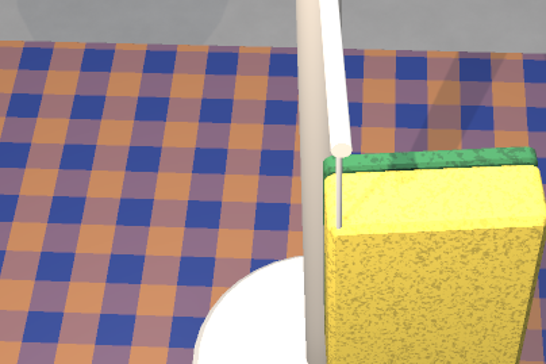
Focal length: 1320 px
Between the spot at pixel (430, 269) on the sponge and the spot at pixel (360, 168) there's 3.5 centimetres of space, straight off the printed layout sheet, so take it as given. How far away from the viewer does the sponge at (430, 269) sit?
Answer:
37.3 centimetres
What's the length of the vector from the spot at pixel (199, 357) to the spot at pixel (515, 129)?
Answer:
22.8 centimetres
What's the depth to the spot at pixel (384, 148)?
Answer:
72.7 centimetres
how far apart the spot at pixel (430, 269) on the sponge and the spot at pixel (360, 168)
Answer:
3.5 centimetres
